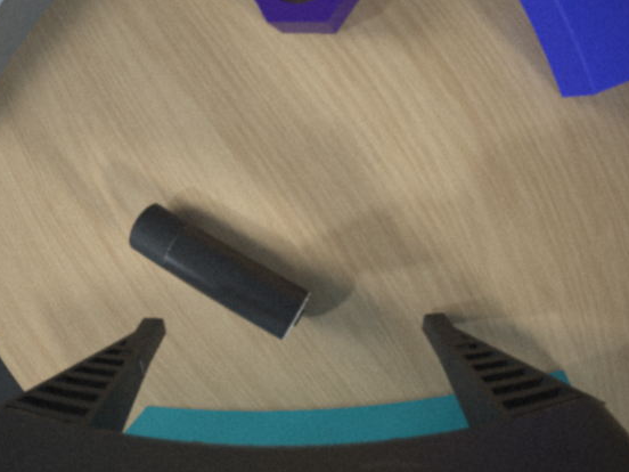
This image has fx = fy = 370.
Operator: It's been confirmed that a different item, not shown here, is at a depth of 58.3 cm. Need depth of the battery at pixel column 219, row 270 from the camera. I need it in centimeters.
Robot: 12.5
